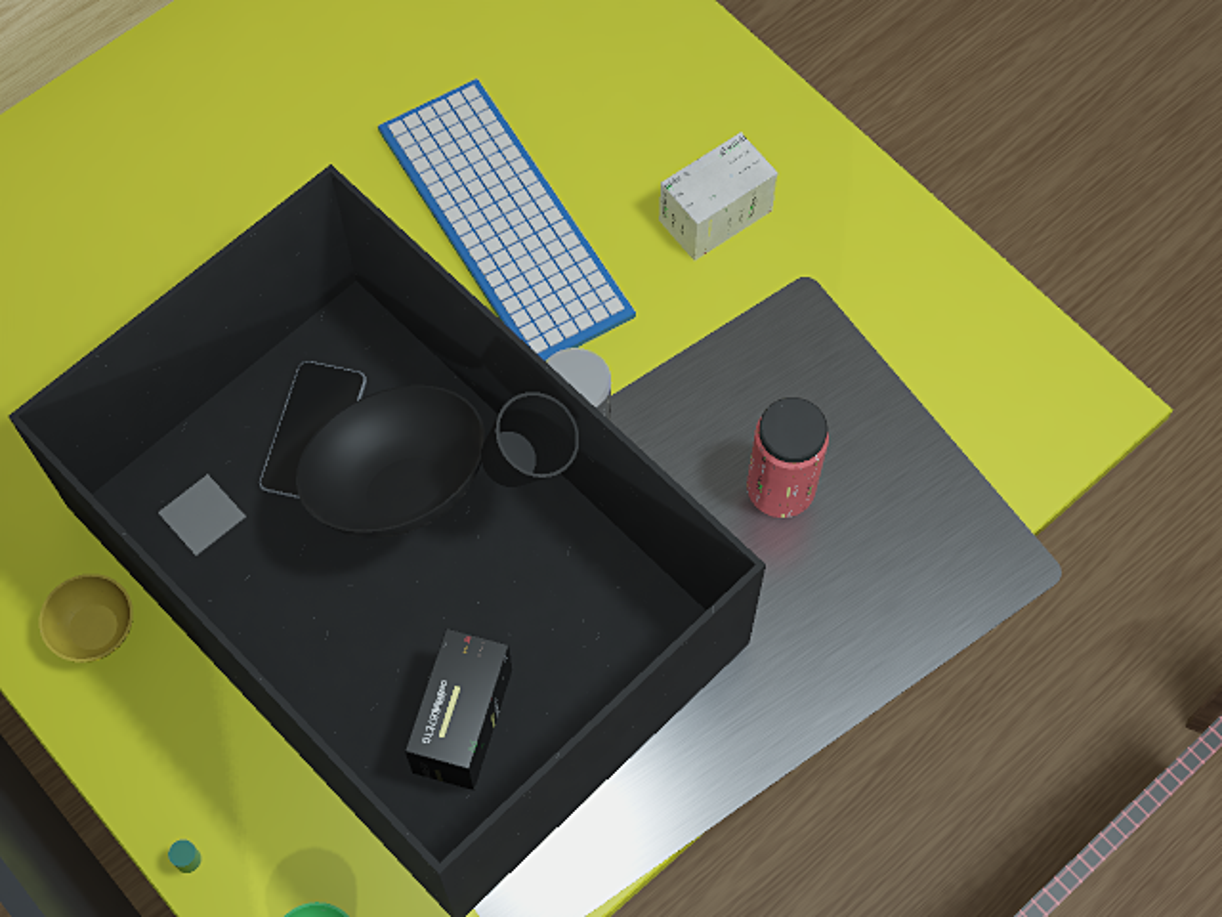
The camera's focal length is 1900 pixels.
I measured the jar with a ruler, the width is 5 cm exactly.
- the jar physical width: 5 cm.
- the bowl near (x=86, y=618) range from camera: 143 cm.
